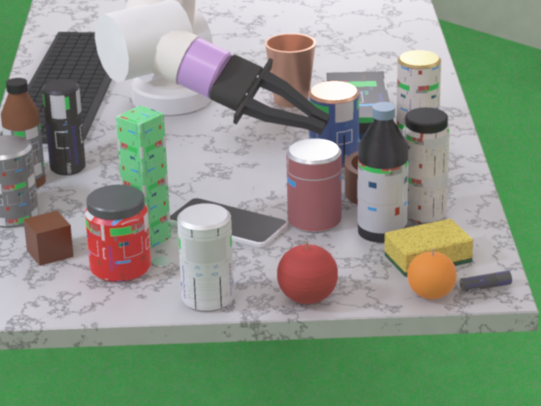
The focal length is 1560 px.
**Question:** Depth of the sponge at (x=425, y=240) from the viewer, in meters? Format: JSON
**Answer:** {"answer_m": 2.03}

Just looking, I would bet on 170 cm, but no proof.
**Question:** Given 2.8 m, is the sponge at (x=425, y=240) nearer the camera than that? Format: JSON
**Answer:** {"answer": true}

